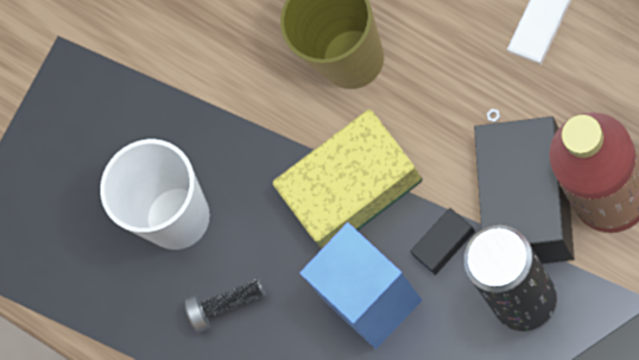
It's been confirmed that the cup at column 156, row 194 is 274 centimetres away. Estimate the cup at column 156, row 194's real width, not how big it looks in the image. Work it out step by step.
Distance from the camera = 274.0 cm (given)
Endpoints: (107, 165), (208, 216)
Span in the image = √((208 − 107)² + (216 − 165)²) = 113 px
Focal length ≈ 3490 px
True span = distance from the camera × span in the image ÷ focal length = 274.0 × 113 ÷ 3490 = 8.9 cm
